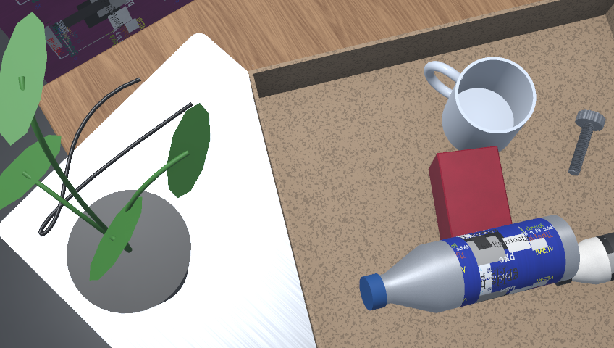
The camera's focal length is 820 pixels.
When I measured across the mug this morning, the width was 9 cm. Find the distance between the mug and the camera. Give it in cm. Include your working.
Physical span = 9.0 cm (given)
Edges: (444, 108), (535, 101)
Span in pixels = sqrt((535 - 444)^2 + (108 - 101)^2) = 91 px
Distance from the camera = focal length * physical span / span in pixels = 820 * 9.0 / 91 = 81.1 cm
